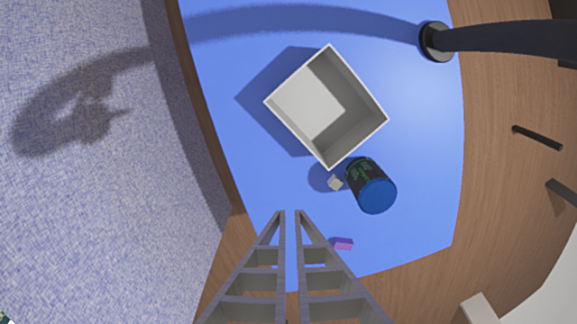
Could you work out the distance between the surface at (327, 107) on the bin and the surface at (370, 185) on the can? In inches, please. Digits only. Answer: 6.5
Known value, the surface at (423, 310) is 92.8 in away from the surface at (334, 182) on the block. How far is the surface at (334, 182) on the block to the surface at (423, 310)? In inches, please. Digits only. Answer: 92.8
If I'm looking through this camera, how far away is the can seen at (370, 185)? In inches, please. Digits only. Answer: 14.1
